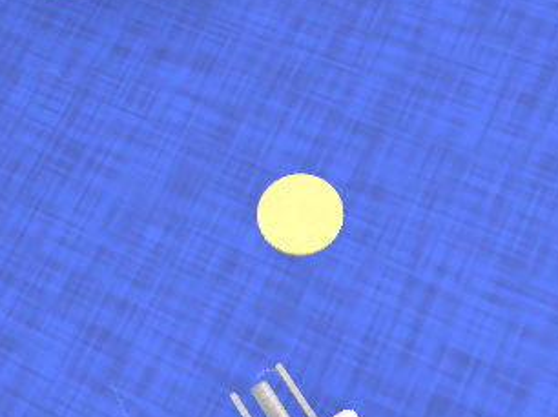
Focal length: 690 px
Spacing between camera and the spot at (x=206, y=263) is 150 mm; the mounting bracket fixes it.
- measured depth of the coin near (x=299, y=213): 152 mm
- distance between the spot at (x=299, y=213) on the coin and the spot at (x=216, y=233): 19 mm
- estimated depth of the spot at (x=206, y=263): 150 mm
